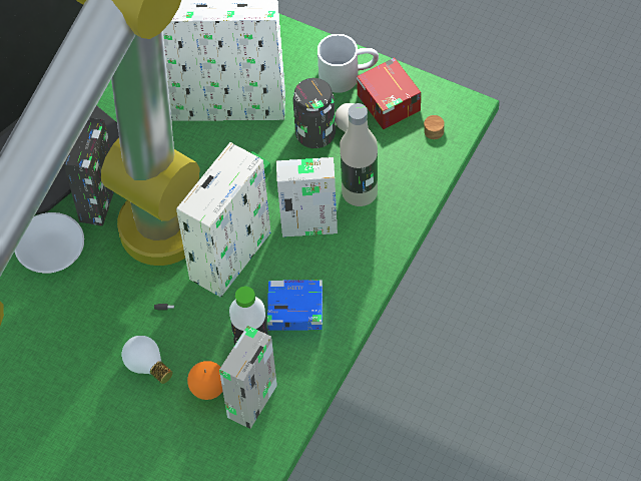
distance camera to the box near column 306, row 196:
2.95 m.
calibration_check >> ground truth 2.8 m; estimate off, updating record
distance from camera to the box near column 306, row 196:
2.8 m.
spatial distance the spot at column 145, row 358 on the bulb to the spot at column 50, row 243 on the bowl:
0.29 m.
